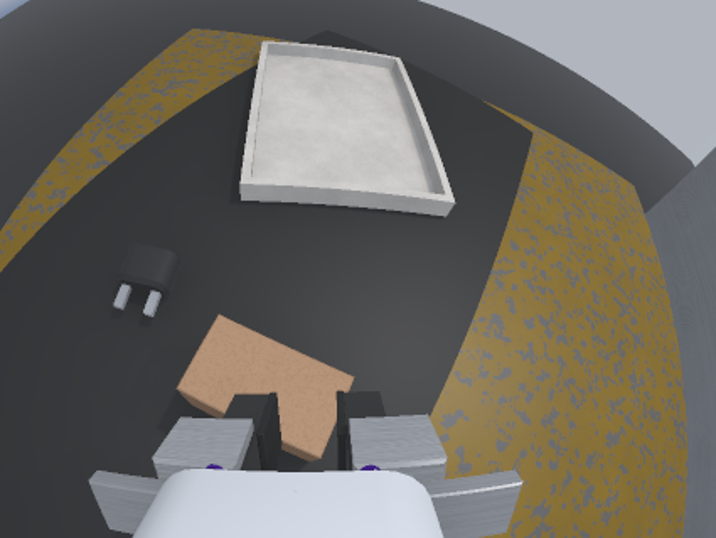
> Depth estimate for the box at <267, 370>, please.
Approx. 0.172 m
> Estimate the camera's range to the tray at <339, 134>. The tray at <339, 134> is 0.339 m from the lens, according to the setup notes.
0.339 m
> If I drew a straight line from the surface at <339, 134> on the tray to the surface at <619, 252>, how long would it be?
Approx. 0.343 m
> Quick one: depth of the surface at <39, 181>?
Approx. 0.245 m
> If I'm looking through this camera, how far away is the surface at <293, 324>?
Approx. 0.234 m
